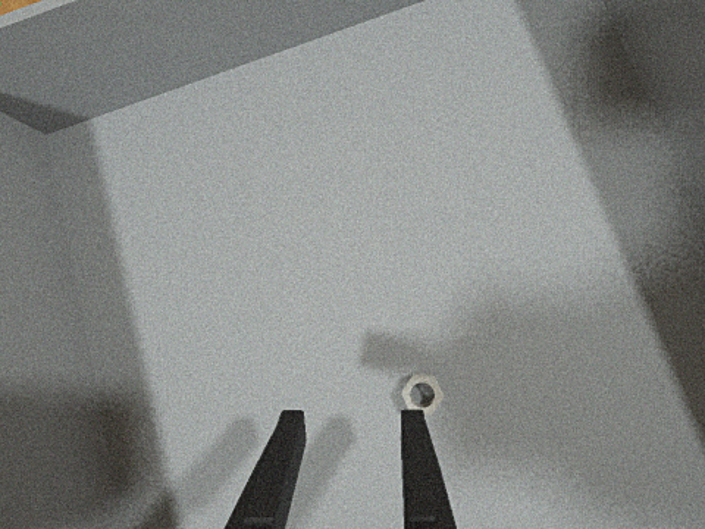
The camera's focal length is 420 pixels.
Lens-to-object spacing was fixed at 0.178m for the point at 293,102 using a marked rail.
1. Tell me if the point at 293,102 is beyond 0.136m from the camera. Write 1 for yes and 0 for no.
1
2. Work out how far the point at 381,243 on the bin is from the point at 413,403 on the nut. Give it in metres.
0.06m
